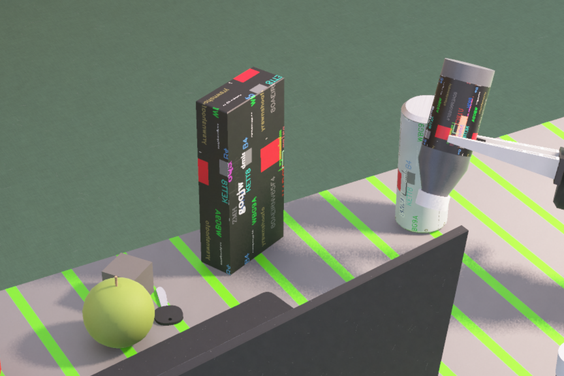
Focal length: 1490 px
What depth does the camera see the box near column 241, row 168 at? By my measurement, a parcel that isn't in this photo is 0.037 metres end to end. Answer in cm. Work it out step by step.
Actual size ≈ 19.1 cm
Opposite edges: (240, 74), (240, 267)
Apparent size = 267 - 74 = 193 px
Distance from the camera = focal length · actual size / apparent size = 1490 · 19.1 / 193 = 147.5 cm
